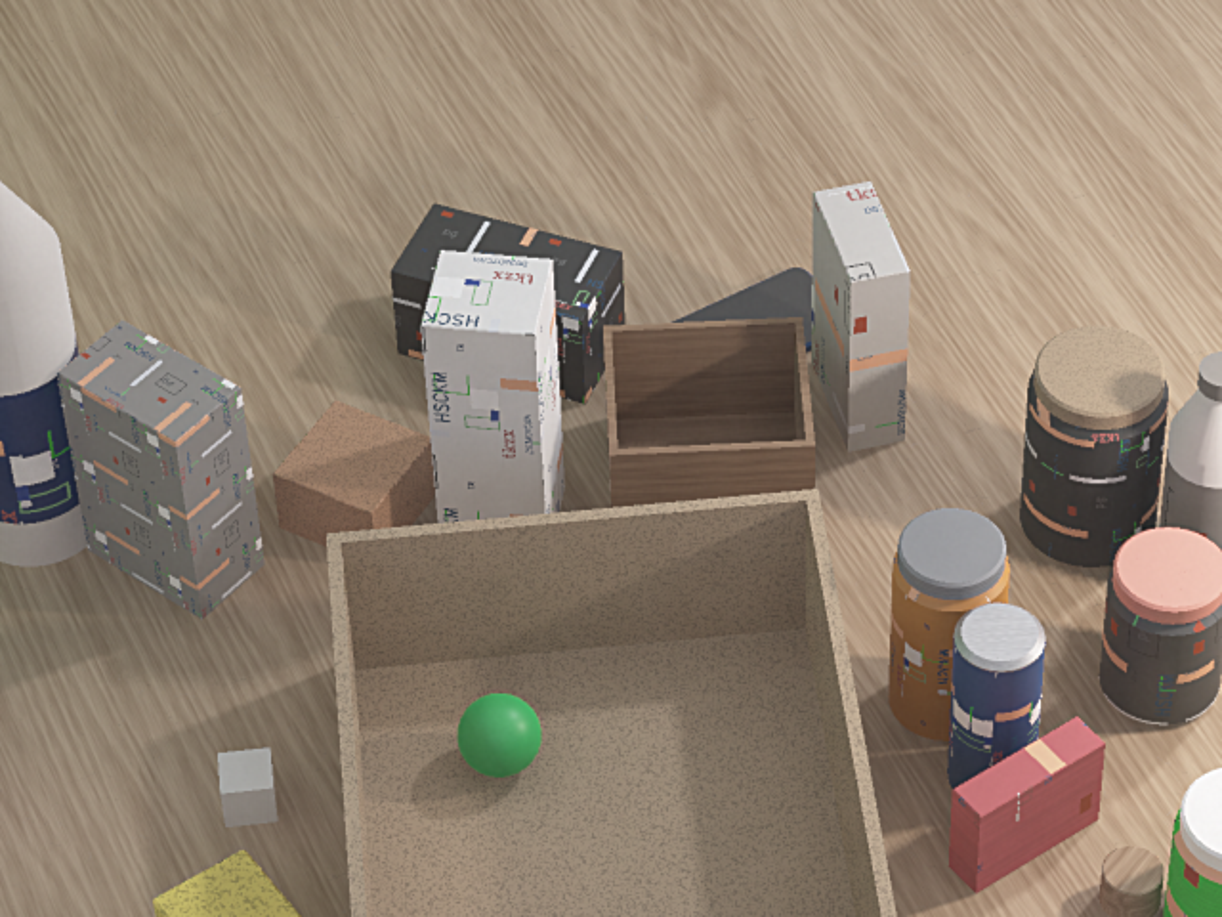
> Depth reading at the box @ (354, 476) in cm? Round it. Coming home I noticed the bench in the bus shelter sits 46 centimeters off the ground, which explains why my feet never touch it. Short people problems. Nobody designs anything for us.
258 centimeters
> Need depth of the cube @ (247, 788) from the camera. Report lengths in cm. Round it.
243 centimeters
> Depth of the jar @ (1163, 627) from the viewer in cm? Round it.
242 centimeters
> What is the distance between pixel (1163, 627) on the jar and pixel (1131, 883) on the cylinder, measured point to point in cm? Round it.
16 centimeters
